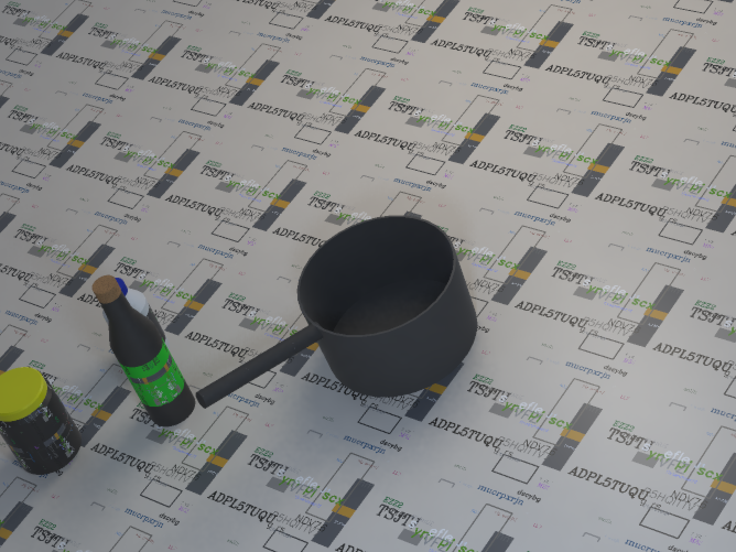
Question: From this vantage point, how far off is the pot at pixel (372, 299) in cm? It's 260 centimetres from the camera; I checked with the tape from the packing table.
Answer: Using the given value, 260 cm.

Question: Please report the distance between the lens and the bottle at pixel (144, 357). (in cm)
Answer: 247 cm from the camera.

